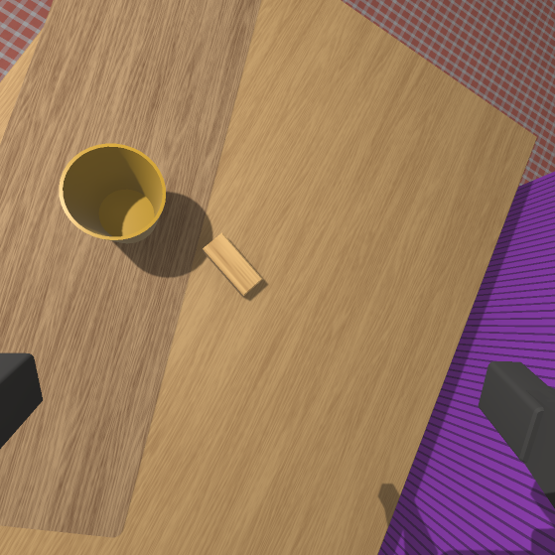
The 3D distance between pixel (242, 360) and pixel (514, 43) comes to 192.4 cm.
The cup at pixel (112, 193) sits 41 cm from the camera.
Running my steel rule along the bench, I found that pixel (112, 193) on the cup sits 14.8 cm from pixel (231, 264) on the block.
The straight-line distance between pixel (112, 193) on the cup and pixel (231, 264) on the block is 14.8 cm.
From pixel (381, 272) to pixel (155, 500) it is 35.6 cm.
